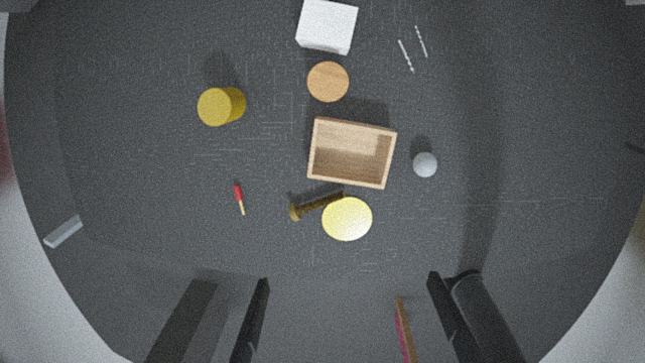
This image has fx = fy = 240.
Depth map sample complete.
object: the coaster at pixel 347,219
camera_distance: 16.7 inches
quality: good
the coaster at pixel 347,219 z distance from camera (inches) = 16.7
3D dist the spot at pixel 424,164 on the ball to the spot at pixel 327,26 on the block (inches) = 9.5
